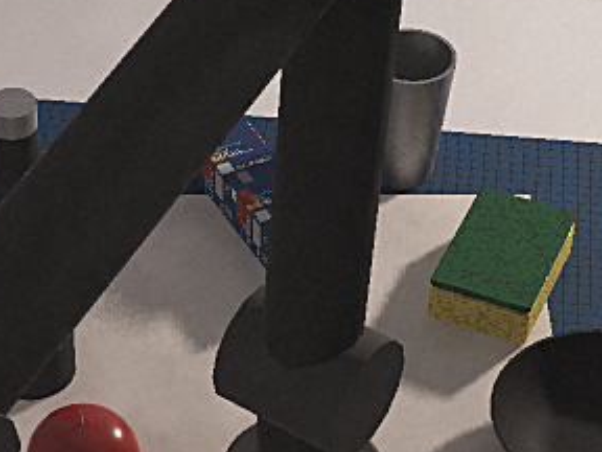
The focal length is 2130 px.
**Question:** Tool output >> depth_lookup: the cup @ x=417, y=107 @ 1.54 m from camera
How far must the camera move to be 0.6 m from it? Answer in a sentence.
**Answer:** That would be 0.94 m.

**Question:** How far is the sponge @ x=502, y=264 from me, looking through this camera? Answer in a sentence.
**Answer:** That's 1.48 m.

